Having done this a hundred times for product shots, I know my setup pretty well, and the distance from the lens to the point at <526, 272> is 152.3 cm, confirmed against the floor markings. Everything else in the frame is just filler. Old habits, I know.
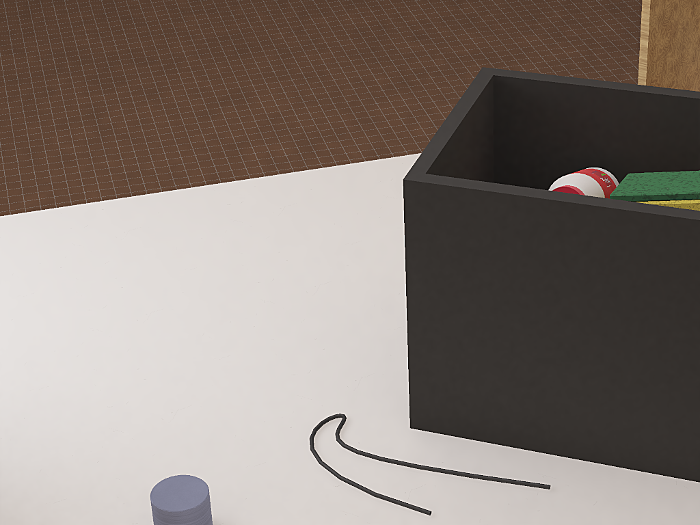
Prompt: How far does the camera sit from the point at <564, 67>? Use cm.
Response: Roughly 437.4 cm.

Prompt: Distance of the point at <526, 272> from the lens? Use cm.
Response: 152.3 cm.

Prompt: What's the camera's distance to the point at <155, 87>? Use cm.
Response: Roughly 437.3 cm.

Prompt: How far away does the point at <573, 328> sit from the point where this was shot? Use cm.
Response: Roughly 153.5 cm.

